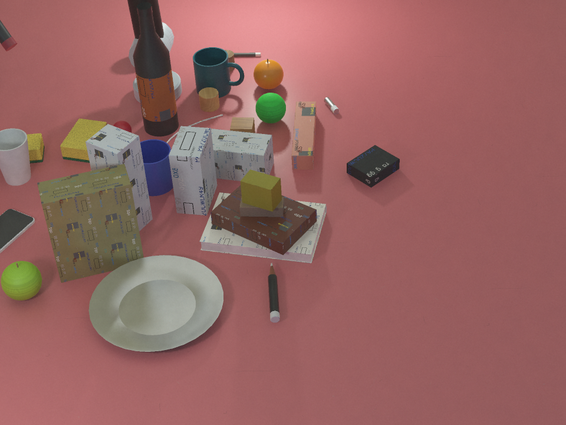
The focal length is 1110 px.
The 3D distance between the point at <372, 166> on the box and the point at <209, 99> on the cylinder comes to 1.4ft.
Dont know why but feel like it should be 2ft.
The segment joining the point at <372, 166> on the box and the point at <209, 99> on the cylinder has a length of 1.4ft.
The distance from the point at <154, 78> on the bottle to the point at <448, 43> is 2.4ft.
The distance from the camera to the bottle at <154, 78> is 7.6ft.
